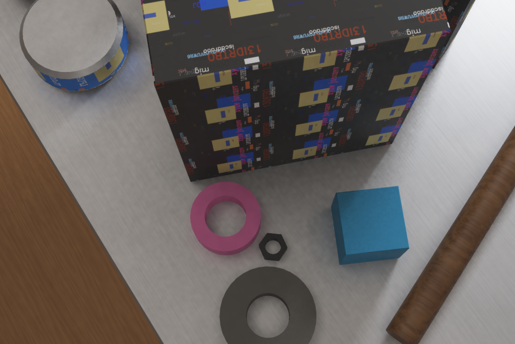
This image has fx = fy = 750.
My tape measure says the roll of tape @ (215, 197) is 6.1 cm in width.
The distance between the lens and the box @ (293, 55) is 46.4 cm.
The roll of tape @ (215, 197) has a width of 6.1 cm.
